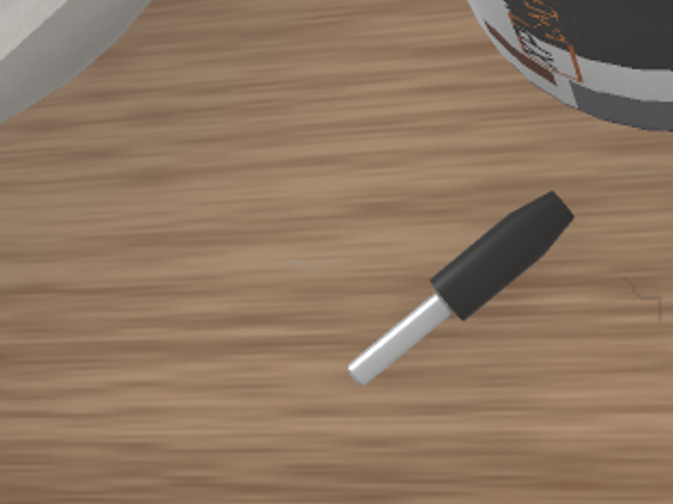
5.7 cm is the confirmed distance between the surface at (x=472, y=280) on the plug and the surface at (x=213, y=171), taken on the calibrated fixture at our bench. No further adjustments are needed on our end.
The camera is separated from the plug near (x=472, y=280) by 17.3 cm.
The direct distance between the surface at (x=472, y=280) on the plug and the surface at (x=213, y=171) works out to 5.7 cm.
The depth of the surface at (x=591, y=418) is 17 cm.
